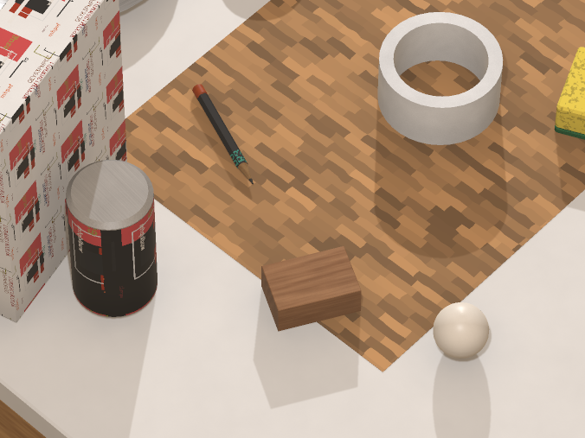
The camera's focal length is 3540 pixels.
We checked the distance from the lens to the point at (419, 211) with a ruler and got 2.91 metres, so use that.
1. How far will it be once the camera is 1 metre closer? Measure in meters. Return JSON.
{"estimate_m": 1.91}
